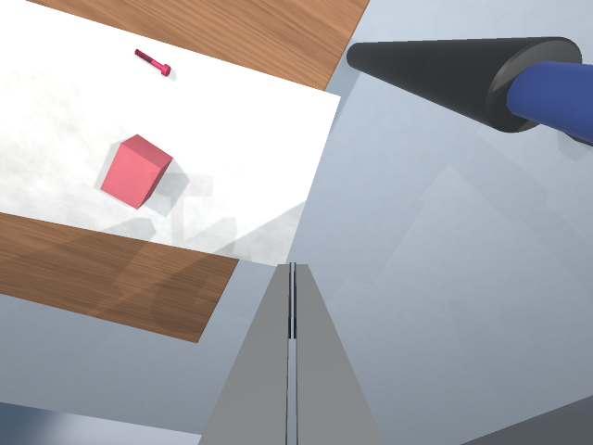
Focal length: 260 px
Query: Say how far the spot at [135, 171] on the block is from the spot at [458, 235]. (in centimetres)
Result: 176.7 cm
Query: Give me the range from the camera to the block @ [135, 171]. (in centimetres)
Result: 30.4 cm
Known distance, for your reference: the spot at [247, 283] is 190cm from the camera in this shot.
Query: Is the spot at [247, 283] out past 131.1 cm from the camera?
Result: yes
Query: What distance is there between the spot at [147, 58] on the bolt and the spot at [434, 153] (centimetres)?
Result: 138.5 cm
